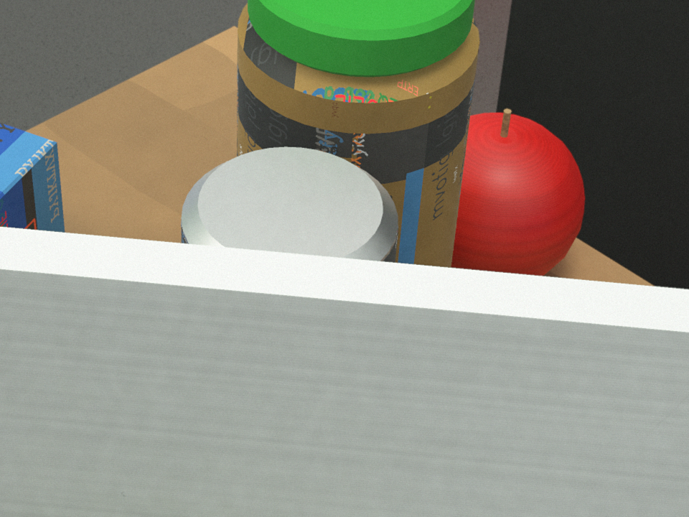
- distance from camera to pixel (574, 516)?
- 0.349 m from the camera.
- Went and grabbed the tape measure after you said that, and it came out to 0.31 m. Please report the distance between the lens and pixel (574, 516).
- 0.31 m, going by the figure you gave.
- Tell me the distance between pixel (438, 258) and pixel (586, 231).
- Straight line: 0.392 m.
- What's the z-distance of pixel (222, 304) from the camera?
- Depth: 0.28 m.
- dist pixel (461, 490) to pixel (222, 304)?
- I get 0.063 m.
